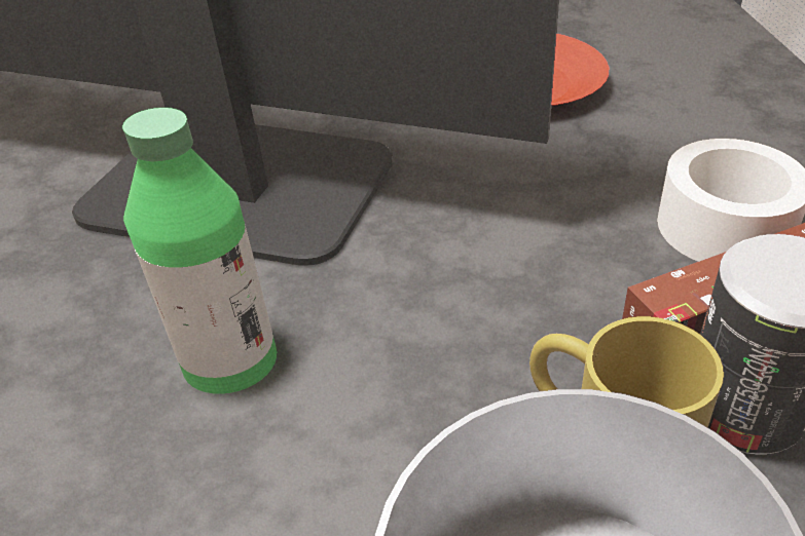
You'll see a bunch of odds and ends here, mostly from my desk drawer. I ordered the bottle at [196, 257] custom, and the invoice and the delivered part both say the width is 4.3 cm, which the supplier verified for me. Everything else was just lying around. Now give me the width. Edge to edge, the bottle at [196, 257] spans 4.3 cm.
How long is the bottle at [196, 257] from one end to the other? The true length of the bottle at [196, 257], not its pixel size, is 12.8 cm.
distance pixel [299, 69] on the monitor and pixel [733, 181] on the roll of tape Pixel [299, 69] on the monitor and pixel [733, 181] on the roll of tape are 25.7 cm apart.
